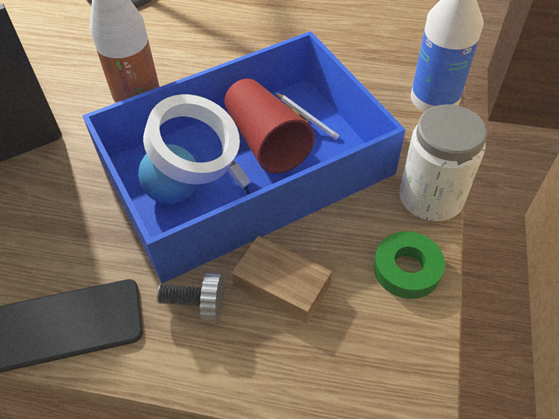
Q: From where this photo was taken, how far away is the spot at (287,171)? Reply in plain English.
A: The distance between the lens and the spot at (287,171) is 27.5 inches.
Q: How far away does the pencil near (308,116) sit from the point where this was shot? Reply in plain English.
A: The camera depth at the pencil near (308,116) is 28.3 inches.
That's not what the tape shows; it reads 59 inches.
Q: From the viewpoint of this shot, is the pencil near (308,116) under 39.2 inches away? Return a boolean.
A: false
